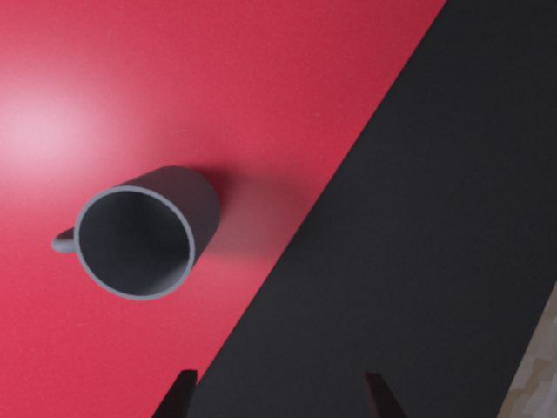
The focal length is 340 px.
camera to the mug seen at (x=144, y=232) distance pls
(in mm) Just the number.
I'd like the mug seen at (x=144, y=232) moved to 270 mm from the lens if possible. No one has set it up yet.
305
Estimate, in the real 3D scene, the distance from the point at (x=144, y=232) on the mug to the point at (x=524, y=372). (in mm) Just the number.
1344
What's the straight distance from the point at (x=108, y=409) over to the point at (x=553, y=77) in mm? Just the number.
513
